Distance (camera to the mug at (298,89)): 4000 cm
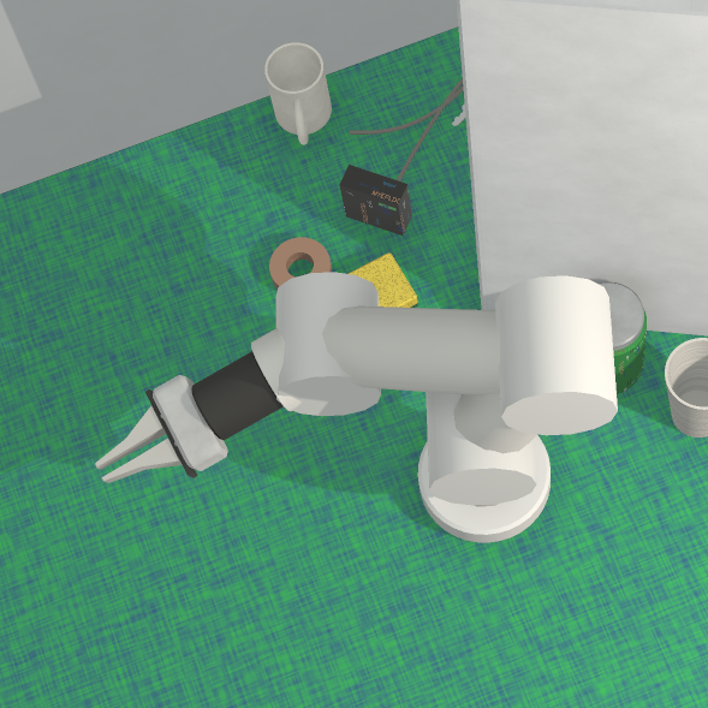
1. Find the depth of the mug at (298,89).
4000 cm can't be right. It looks like about 261 cm.
